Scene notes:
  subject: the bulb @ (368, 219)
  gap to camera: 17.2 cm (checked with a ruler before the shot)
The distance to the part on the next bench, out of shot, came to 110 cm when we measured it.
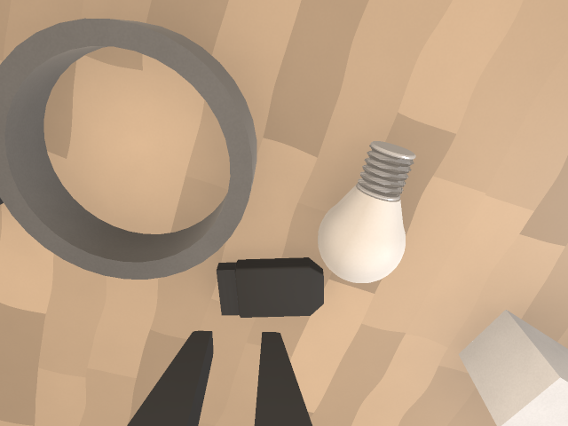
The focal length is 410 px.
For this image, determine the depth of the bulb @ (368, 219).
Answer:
Using the given value, 17.2 cm.
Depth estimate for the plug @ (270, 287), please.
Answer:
Depth: 21.2 cm.
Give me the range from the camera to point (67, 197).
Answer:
20.1 cm.
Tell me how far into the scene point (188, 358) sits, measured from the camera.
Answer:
It's 10.3 cm away.
